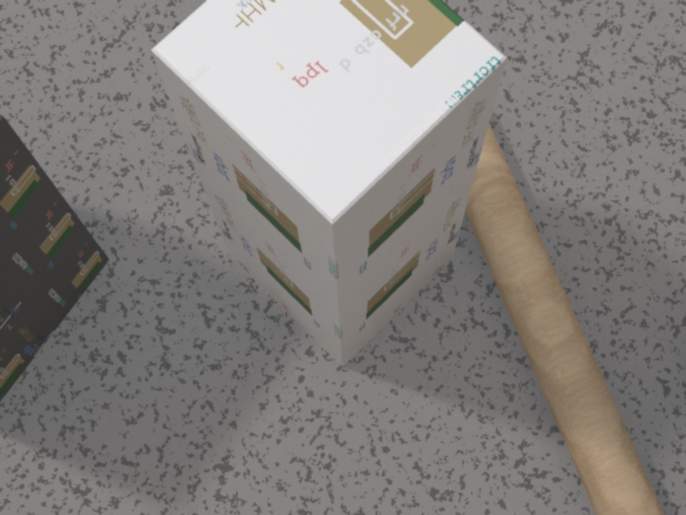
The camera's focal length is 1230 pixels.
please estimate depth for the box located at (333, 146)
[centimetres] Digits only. 32.1
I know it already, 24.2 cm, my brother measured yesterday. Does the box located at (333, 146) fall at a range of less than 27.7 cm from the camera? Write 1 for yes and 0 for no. 1
